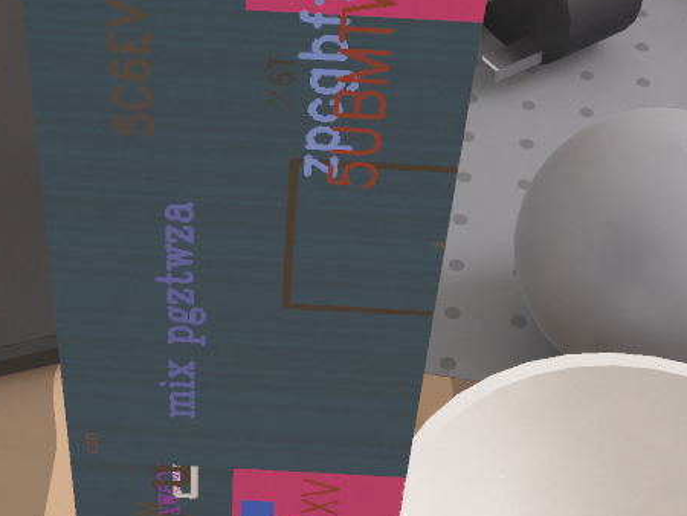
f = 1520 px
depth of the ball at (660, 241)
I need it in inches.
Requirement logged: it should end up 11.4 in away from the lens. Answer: 11.1 in.
